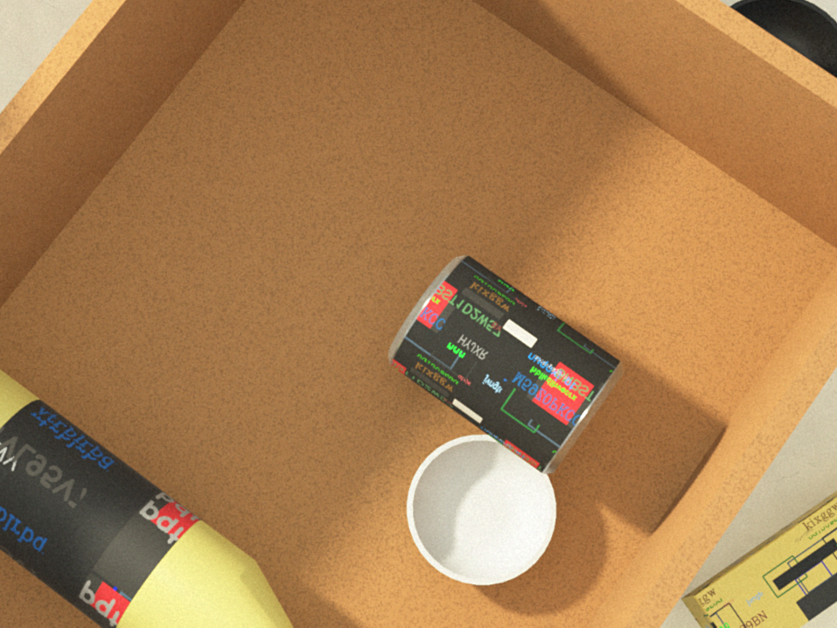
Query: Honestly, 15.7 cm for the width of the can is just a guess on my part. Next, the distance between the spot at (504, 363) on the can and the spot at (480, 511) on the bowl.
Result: 10.5 cm
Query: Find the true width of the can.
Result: 7.2 cm
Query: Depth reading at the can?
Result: 92.8 cm
